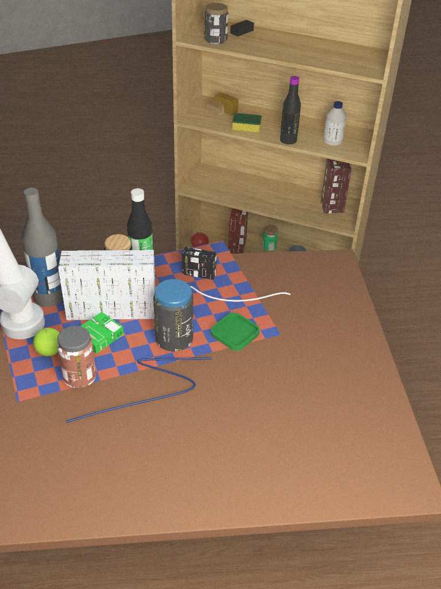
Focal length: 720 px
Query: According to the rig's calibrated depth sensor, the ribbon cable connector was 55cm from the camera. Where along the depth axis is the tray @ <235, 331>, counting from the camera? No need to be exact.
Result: about 166cm
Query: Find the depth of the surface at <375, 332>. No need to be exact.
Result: about 168cm
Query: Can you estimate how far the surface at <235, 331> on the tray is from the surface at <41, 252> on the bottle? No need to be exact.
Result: about 47cm
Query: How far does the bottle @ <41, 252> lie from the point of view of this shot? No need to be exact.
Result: about 160cm
